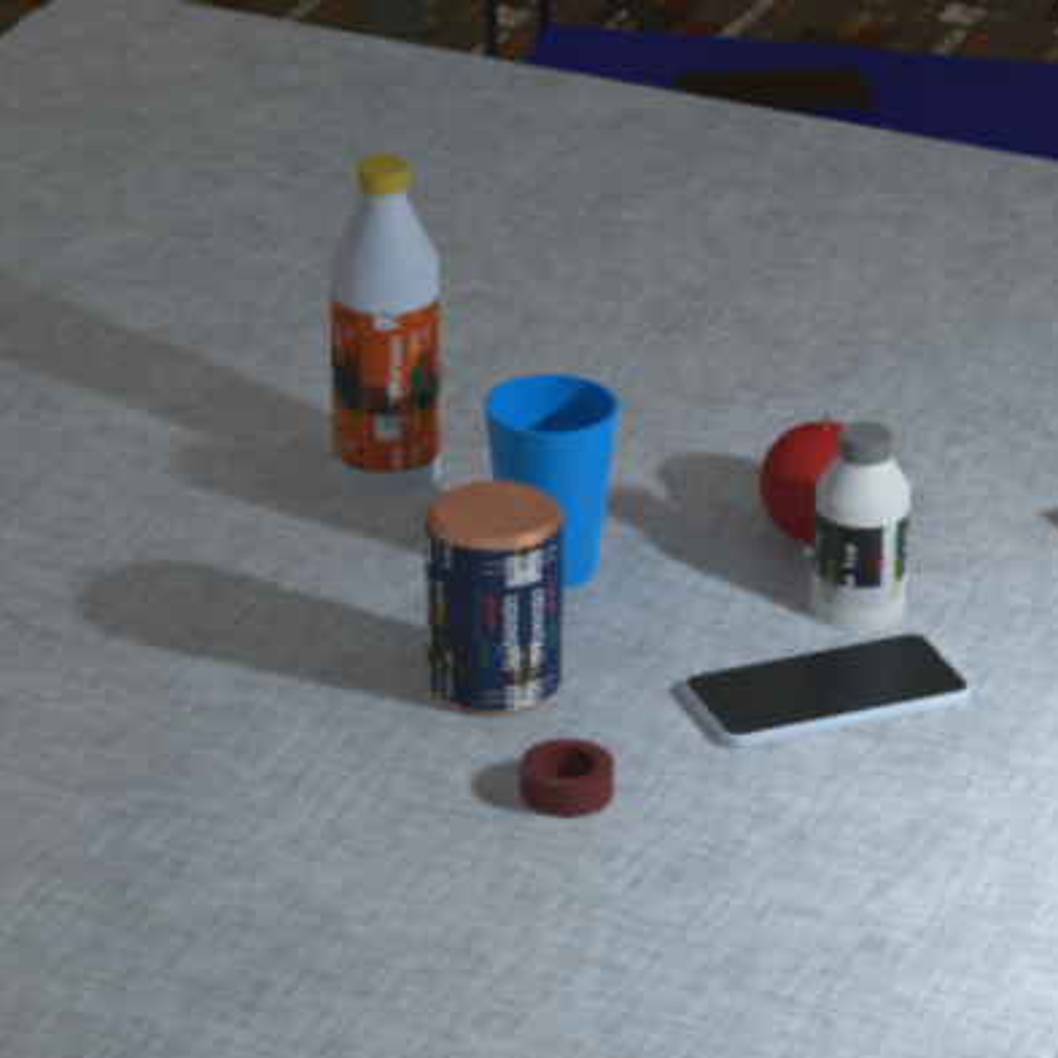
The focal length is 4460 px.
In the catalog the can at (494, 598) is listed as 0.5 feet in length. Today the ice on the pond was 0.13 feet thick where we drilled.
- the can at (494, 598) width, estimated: 0.3 feet
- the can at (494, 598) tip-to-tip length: 0.5 feet
